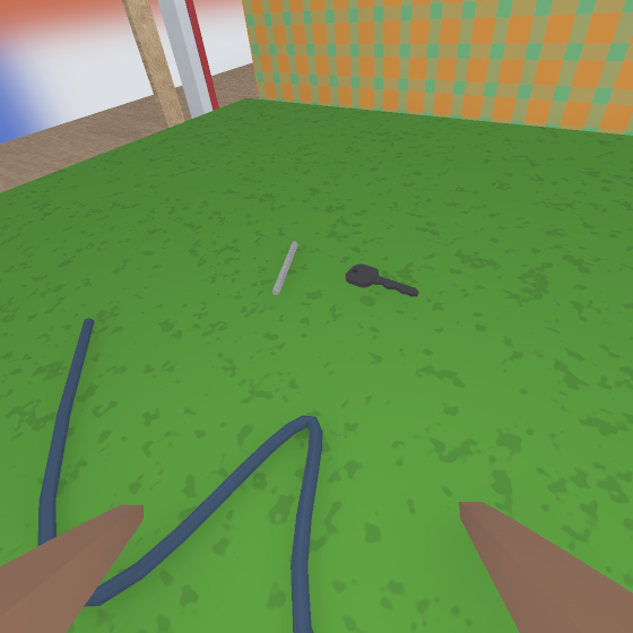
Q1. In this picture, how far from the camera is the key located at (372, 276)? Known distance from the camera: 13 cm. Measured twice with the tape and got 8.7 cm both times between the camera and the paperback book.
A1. 13 cm

